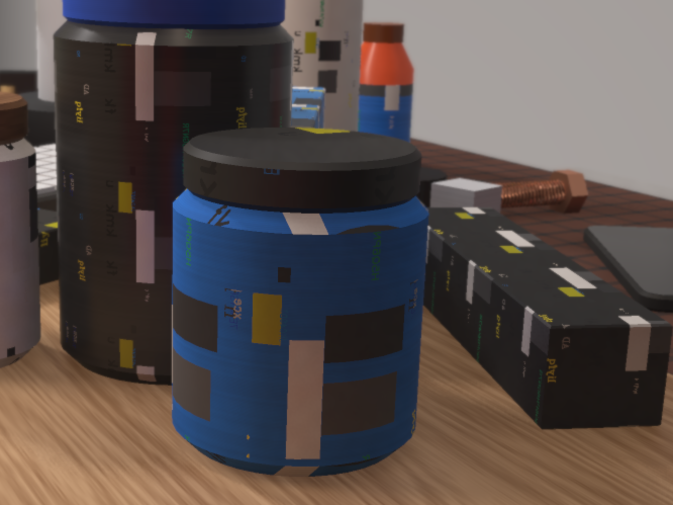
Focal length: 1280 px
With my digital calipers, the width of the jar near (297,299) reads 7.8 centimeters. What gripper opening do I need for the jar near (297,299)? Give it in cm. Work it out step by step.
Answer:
Actual size: about 7.8 cm (given)
No estimate is needed, so the answer is 7.8 cm.
